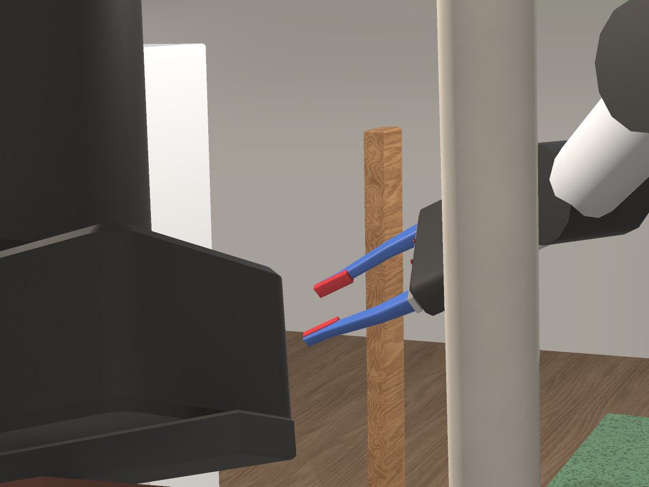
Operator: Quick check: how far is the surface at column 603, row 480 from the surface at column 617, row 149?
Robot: Between the surface at column 603, row 480 and the surface at column 617, row 149, the distance is 0.344 metres.
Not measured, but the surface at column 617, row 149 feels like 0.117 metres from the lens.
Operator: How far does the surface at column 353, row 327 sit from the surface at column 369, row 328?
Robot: The distance from the surface at column 369, row 328 to the surface at column 353, row 327 is 2.034 metres.
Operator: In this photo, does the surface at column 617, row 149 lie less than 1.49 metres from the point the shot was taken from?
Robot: Yes.
